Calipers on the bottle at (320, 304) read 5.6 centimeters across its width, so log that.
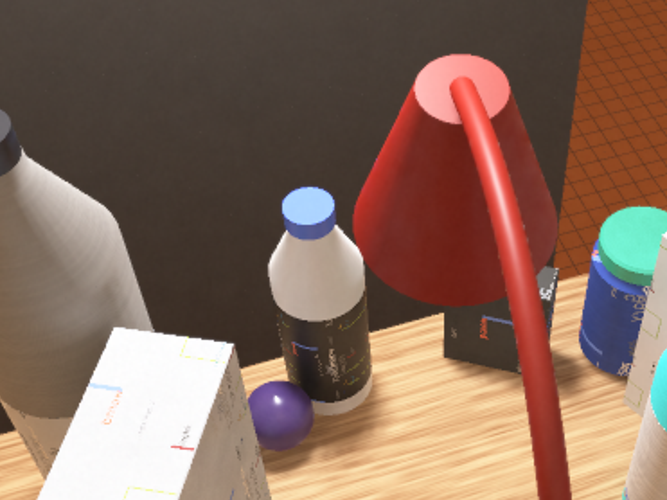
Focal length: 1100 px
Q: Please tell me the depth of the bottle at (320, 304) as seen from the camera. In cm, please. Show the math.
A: Real size = 5.6 cm (from the question)
Edge pixels: (275, 309), (365, 293)
Size in pixels = √((365 − 275)² + (309 − 293)²) = 91 px
Depth = focal length × real size / size in pixels = 1100 × 5.6 / 91 = 67.7 cm
